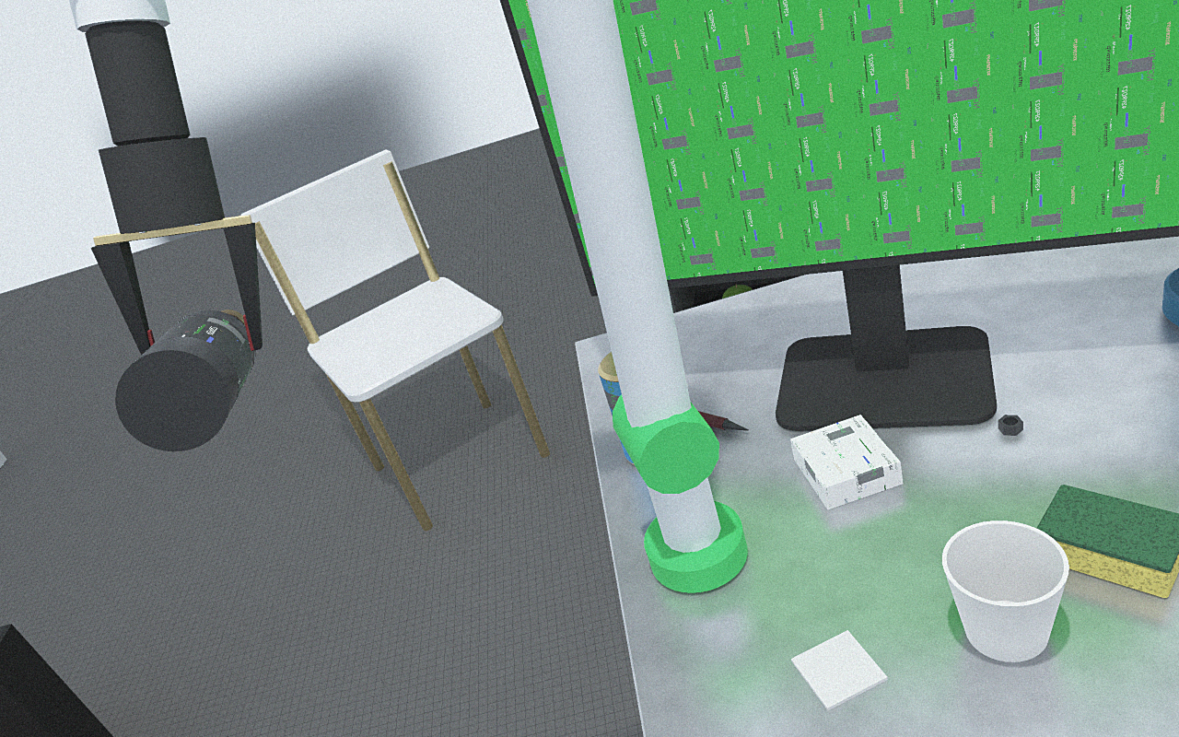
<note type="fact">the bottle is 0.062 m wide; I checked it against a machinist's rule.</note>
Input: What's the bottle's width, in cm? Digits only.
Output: 6.2
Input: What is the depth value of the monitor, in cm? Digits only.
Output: 89.3
